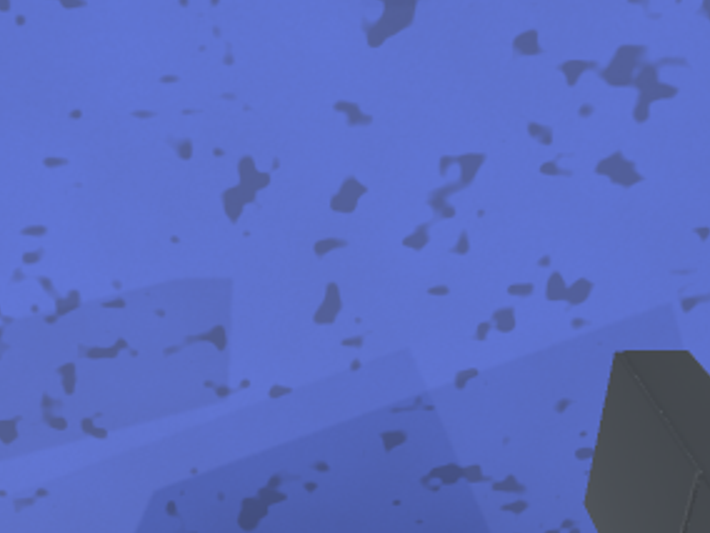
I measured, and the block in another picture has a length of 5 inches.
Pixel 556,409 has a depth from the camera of 7.3 inches.
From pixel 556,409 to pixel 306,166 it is 2.7 inches.
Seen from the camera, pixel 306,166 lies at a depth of 5.9 inches.
